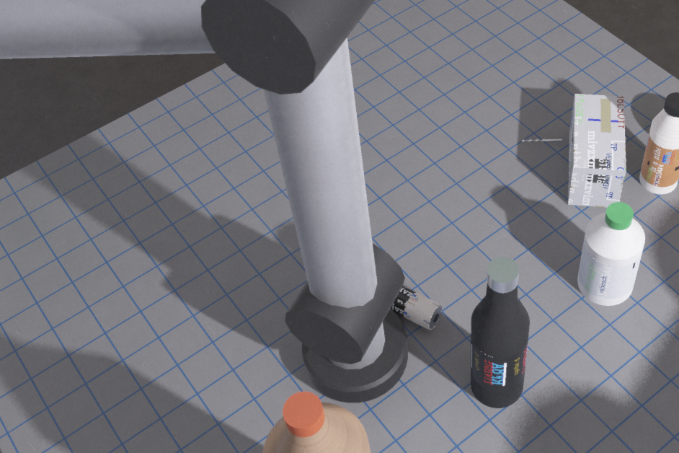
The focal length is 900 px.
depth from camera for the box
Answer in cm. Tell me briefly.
Around 114.7 centimeters.
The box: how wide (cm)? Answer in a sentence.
My estimate is 7 centimeters.
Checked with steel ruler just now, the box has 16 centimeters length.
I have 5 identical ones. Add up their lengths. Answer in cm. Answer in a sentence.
That would be 80 centimeters.
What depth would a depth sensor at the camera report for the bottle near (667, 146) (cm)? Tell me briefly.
120.6 centimeters from the camera.
